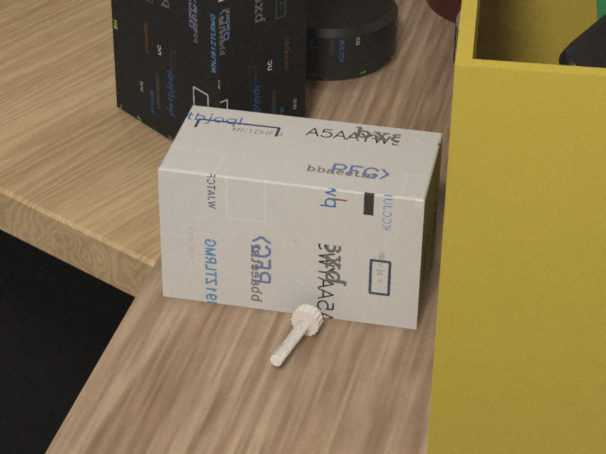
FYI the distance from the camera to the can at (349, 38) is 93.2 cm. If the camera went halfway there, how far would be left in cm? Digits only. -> 46.6
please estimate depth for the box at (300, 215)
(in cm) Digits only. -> 72.7
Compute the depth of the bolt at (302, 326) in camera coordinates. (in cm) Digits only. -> 73.5
